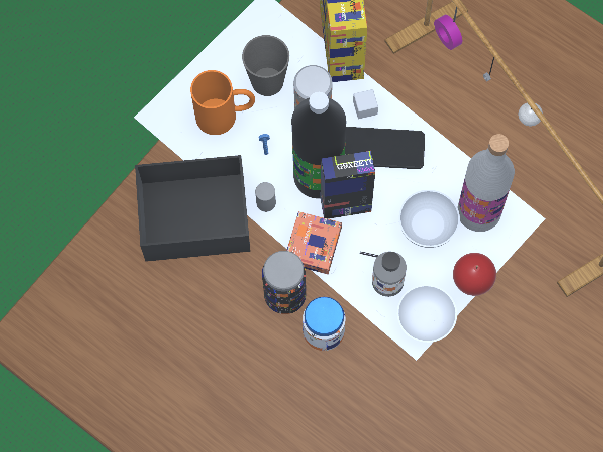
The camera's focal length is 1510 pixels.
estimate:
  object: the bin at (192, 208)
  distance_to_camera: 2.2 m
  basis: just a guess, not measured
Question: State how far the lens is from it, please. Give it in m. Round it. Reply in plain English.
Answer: Looks like 2.6 m.

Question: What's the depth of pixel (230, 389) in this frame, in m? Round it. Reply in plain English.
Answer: Somewhere near 2.5 m.

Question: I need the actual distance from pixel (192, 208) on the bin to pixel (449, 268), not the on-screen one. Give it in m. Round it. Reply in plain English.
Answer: Close to 0.5 m.

